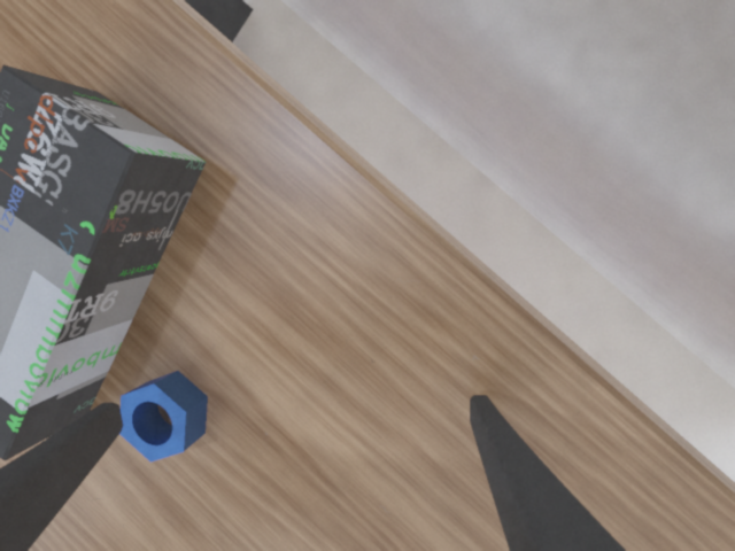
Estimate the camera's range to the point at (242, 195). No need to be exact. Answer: 15cm
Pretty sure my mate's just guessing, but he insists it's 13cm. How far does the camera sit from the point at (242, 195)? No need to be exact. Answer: 15cm
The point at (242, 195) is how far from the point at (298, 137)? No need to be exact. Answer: 3cm
